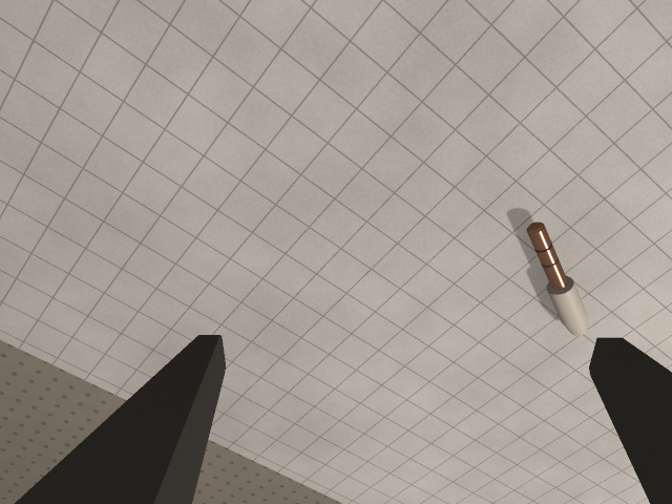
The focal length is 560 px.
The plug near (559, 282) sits 0.21 m from the camera.
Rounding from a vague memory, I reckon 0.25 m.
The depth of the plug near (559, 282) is 0.21 m.
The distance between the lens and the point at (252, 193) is 0.2 m.
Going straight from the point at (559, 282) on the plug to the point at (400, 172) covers 0.07 m.
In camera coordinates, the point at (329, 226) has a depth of 0.21 m.
